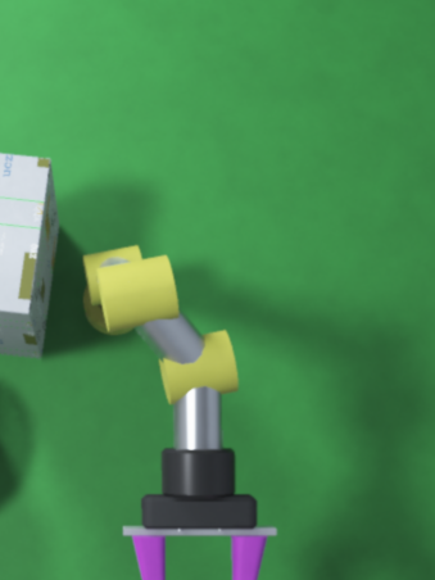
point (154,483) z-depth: 1321mm
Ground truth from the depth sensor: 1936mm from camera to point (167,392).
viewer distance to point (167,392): 1936mm
